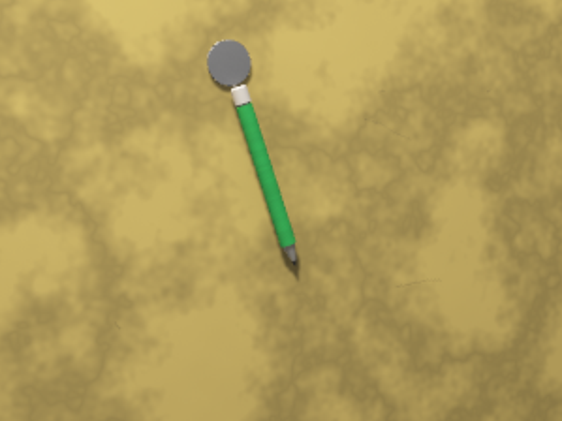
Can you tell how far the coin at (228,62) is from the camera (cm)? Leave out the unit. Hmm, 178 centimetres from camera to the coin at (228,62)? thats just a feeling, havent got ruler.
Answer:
38
